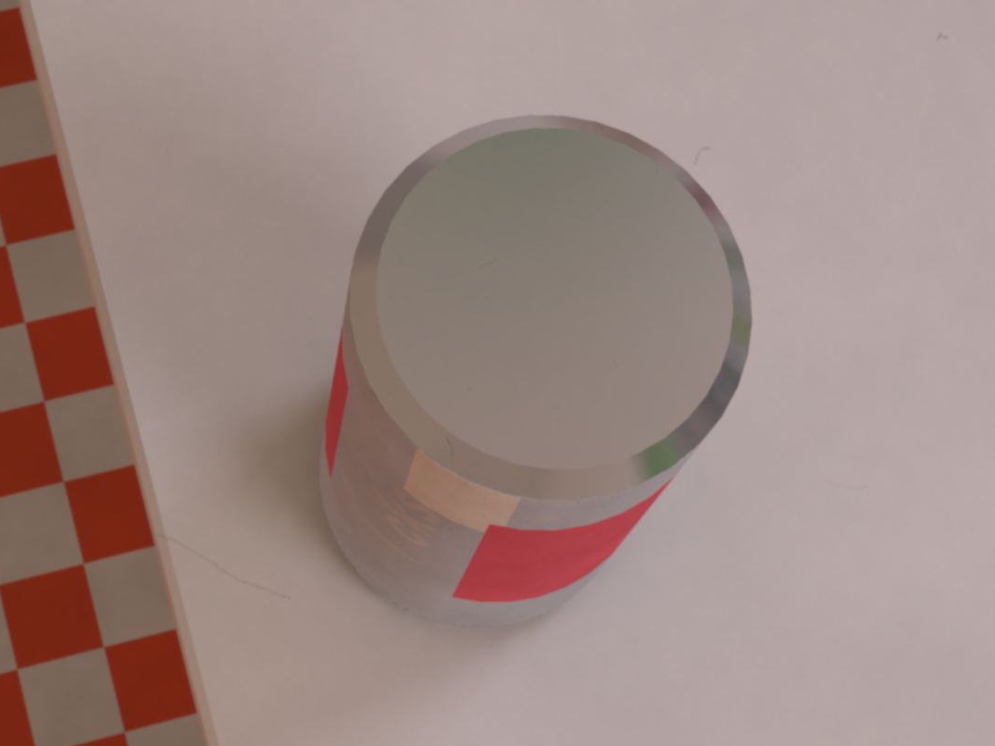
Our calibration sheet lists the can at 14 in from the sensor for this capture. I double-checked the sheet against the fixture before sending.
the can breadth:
2.5 in
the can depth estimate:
14 in
